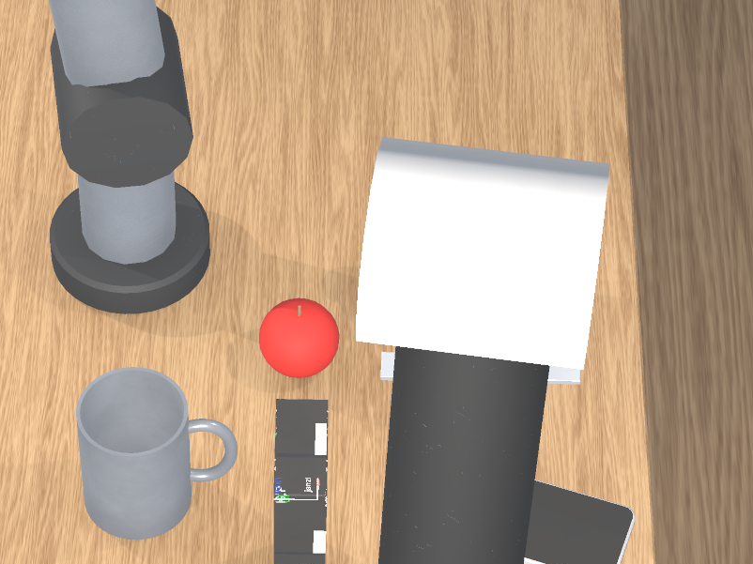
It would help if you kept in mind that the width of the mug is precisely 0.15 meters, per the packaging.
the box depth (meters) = 2.33
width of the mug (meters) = 0.15
